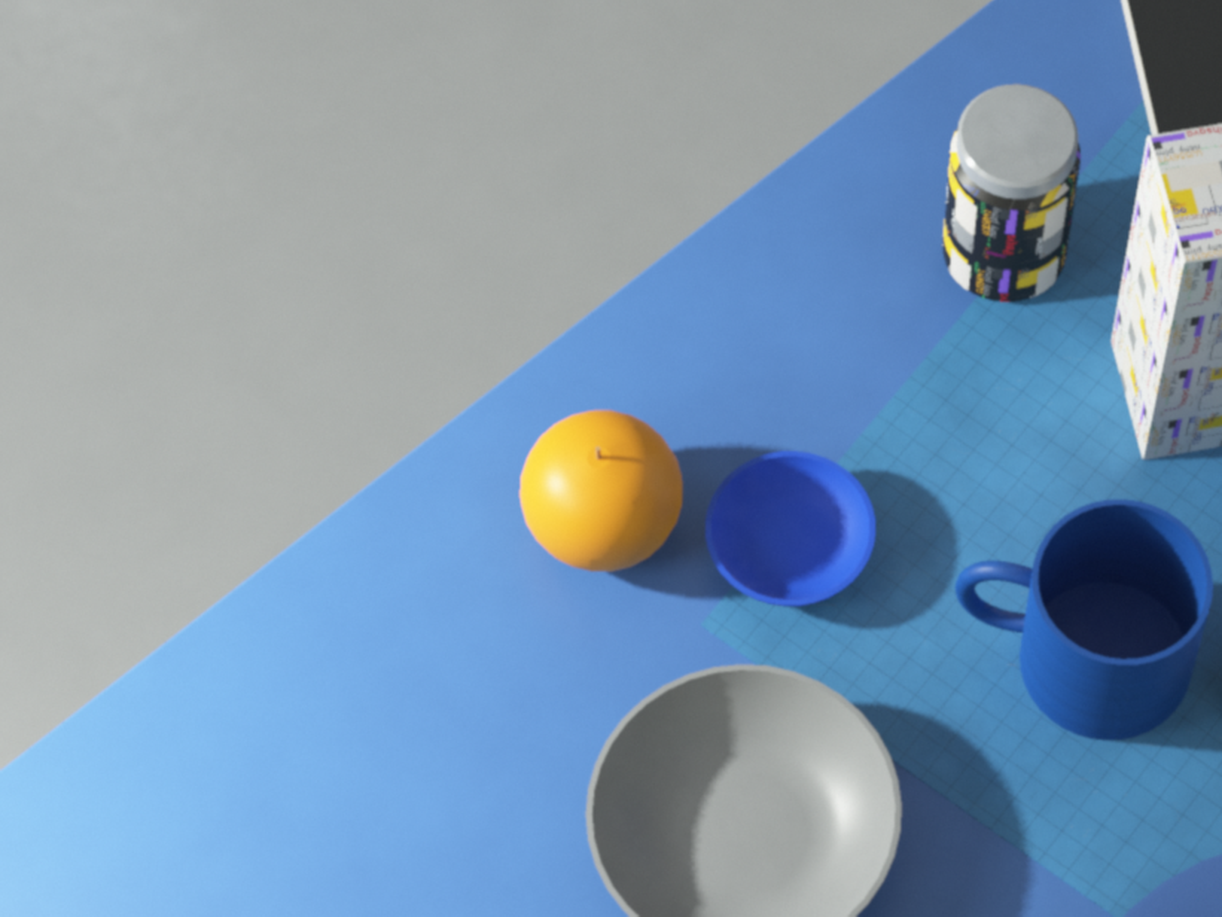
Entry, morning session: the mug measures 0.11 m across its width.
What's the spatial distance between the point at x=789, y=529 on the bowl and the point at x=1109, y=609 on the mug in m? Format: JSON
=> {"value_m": 0.16}
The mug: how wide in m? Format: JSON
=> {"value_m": 0.11}
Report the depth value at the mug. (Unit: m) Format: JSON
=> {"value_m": 1.8}
